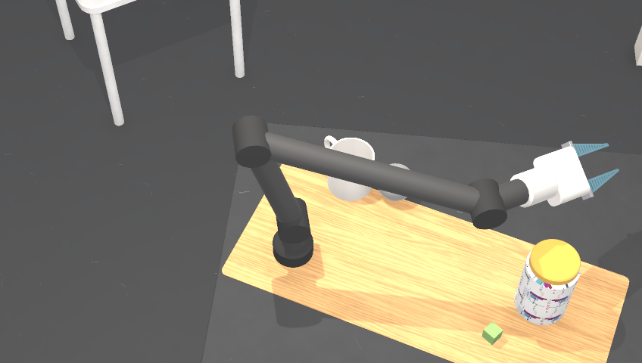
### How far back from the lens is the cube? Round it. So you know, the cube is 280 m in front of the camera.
It looks closer to 1.7 m, so I'd double-check that 280 m.

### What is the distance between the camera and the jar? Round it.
around 1.6 m

